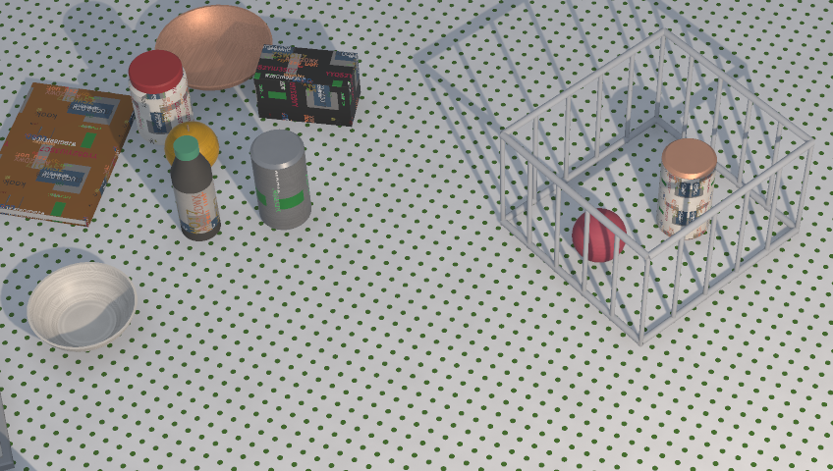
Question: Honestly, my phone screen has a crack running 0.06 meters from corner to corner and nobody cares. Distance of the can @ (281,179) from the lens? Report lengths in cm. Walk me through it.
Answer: Actual span ≈ 6.4 cm
Edge pixels: (254, 182), (306, 176)
Span in pixels = √((306 − 254)² + (182 − 176)²) = 52 px
Focal length ≈ 1960 px
Distance = focal length × actual span ÷ span in pixels = 1960 × 6.4 ÷ 52 = 241.2 cm
